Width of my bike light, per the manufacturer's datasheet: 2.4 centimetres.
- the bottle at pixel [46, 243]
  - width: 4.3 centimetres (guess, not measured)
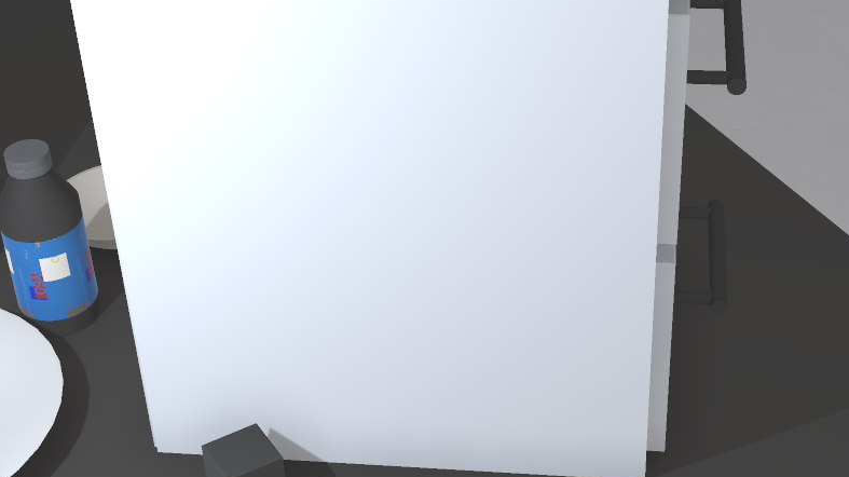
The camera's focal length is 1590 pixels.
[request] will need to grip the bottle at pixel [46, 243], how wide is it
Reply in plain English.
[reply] The bottle at pixel [46, 243] has a width of 5.5 centimetres.
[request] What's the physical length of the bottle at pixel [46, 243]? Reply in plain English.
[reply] The longest visible dimension of the bottle at pixel [46, 243] is 14.5 centimetres.
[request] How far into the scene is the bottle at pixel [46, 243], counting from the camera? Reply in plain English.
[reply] In camera coordinates, the bottle at pixel [46, 243] has a depth of 108.3 centimetres.
